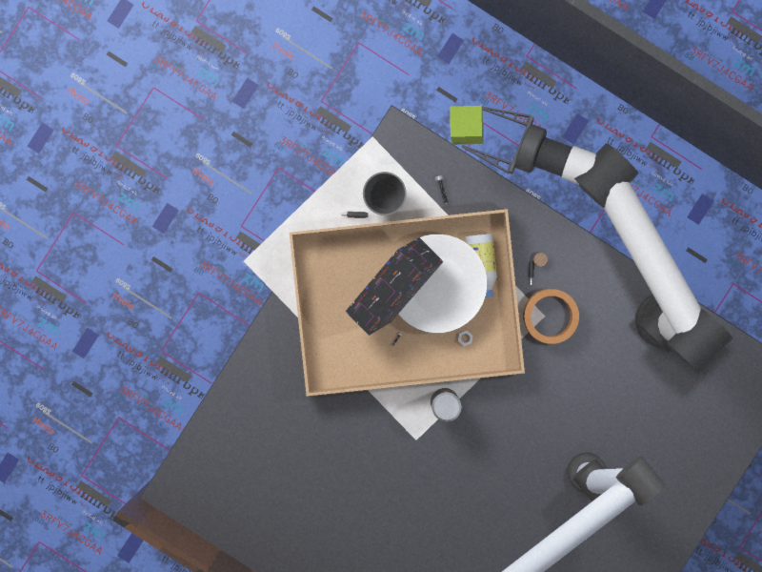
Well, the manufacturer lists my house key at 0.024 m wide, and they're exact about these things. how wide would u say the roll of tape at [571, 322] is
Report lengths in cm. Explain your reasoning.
Depth ≈ 396.0 cm
Edge pixels: (531, 335), (570, 296)
Span in the image = sqrt((570 - 531)^2 + (335 - 296)^2) = 55 px
Focal length ≈ 2160 px
Real span = depth * span in the image / focal length = 396.0 * 55 / 2160 = 10.1 cm
